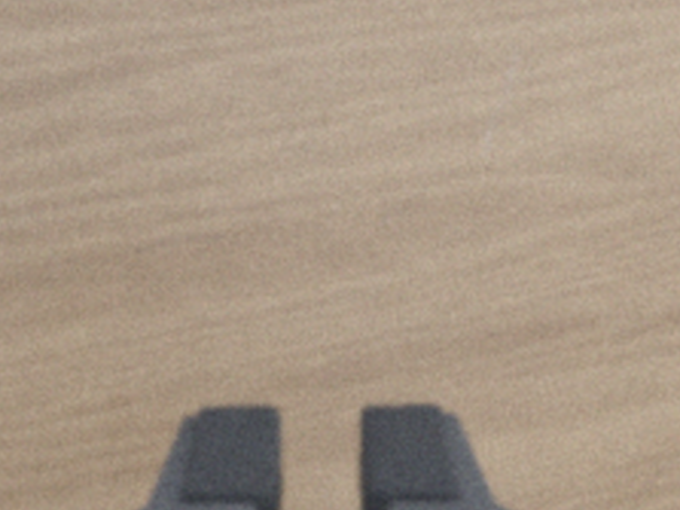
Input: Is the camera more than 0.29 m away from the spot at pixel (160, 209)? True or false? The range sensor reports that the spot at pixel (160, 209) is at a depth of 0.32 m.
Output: True
